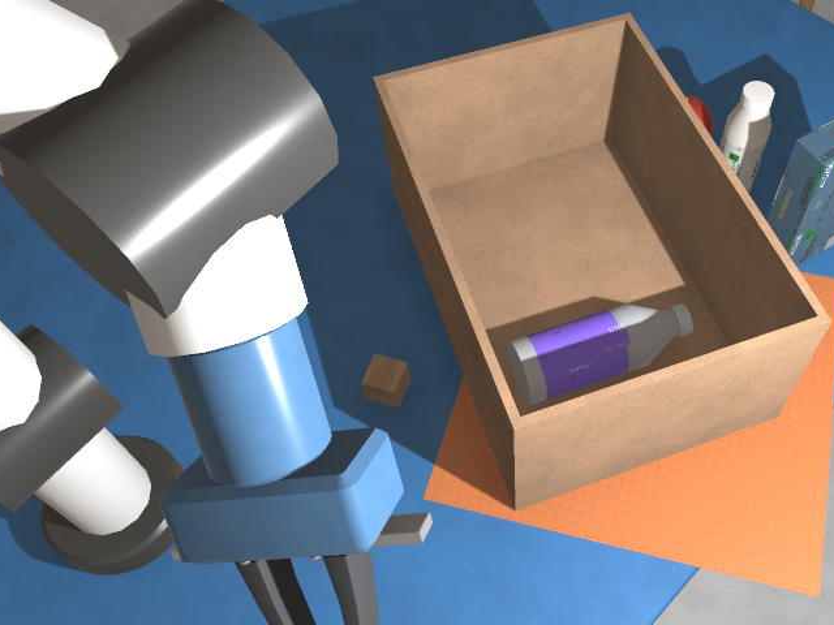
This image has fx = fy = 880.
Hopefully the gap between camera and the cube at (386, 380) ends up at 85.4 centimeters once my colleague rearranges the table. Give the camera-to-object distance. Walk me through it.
Real size ≈ 3.9 cm
Edge pixels: (365, 374), (406, 386)
Apparent size = √((406 - 365)² + (386 - 374)²) = 43 px
Distance from the camera = focal length · real size / apparent size = 880 · 3.9 / 43 = 79.8 cm
